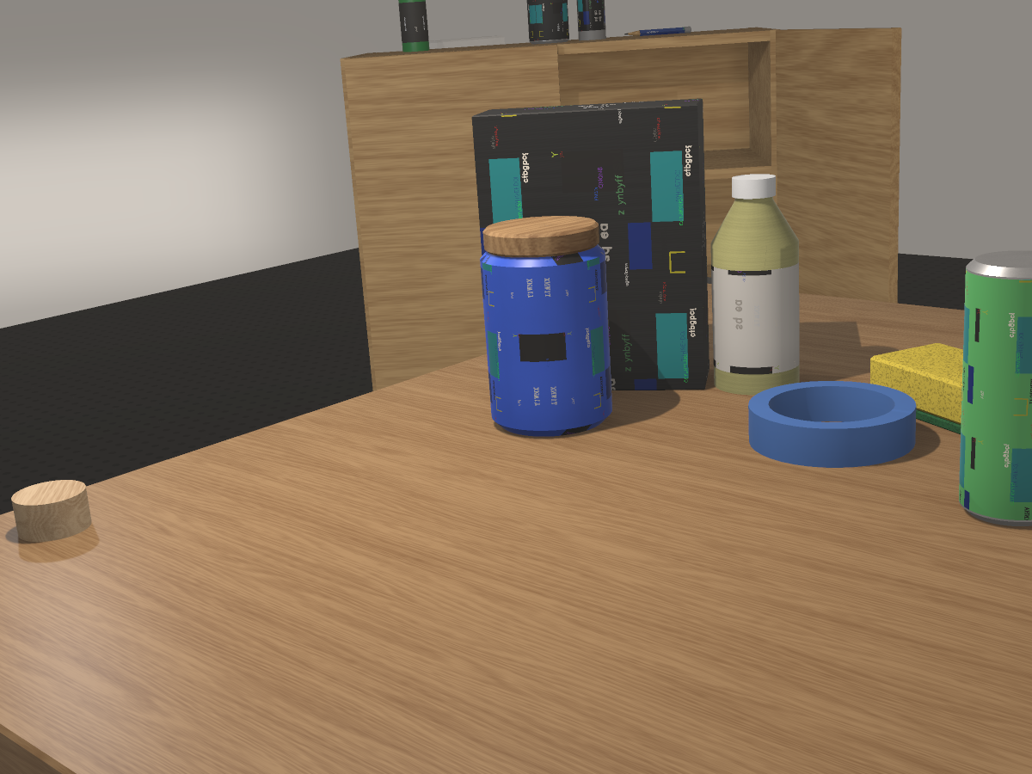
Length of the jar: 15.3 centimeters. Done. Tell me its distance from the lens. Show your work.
True size = 15.3 cm (as stated)
Edge pixels: (540, 217), (553, 435)
Size in the image = √((553 - 540)² + (435 - 217)²) = 218 px
Focal length ≈ 1300 px
Depth = focal length · true size / size in the image = 1300 · 15.3 / 218 = 91.2 cm
